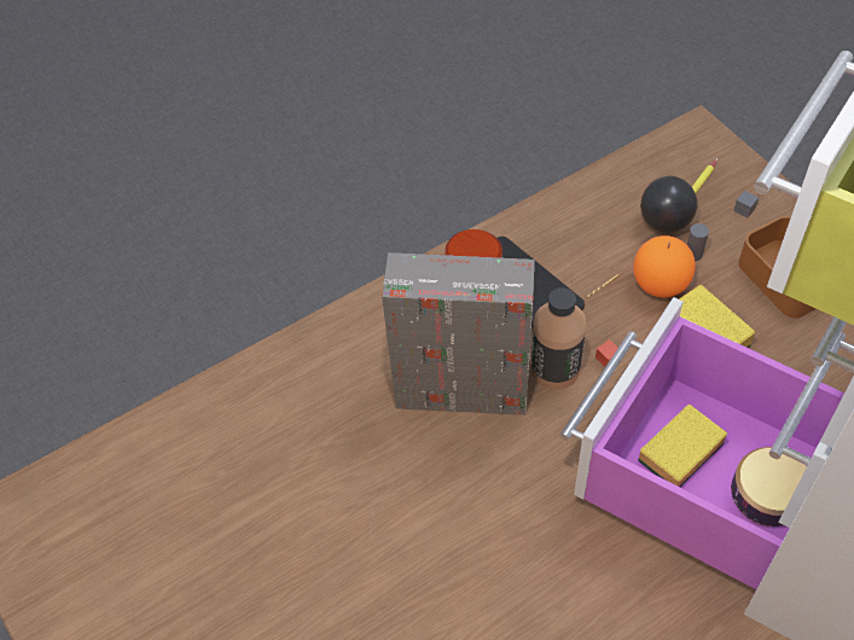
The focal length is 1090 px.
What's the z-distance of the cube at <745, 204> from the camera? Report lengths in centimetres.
142.6 cm
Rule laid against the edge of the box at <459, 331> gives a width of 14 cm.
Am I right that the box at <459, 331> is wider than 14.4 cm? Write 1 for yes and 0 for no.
0
